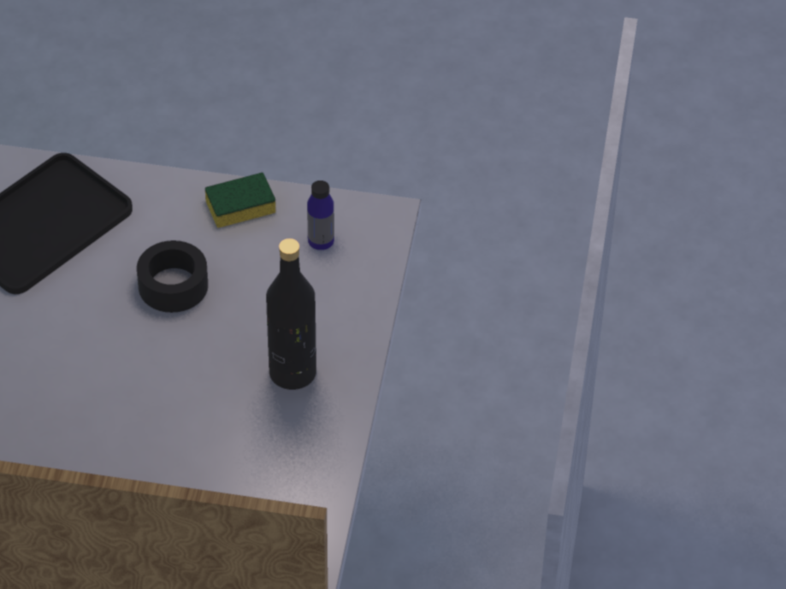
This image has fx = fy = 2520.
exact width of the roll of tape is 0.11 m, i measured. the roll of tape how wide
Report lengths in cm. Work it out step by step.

Real span ≈ 11.0 cm, as given
No estimate is needed, so the answer is 11.0 cm.
